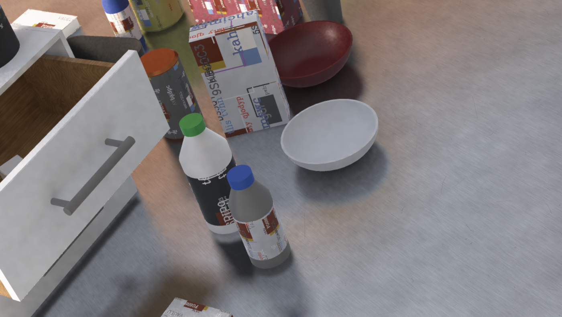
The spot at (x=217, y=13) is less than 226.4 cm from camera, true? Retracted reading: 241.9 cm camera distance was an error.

Yes.

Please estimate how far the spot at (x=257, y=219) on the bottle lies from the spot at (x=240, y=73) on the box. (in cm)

About 28 cm.

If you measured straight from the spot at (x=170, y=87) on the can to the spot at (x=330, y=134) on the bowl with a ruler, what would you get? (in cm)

About 23.5 cm.

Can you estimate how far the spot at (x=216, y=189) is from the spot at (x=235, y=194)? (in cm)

About 8.3 cm.

